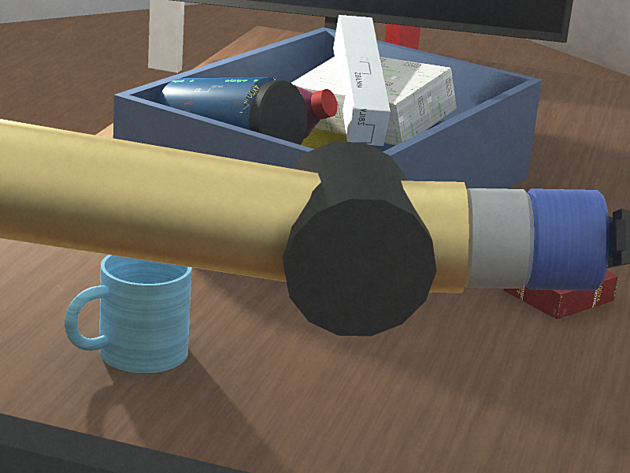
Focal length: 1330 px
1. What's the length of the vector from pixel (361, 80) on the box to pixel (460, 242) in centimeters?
66 centimetres
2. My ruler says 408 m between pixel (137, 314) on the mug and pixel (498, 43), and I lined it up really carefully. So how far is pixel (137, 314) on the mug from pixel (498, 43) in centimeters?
That 408 m doesn't fit this picture. I'd estimate 408 centimetres.
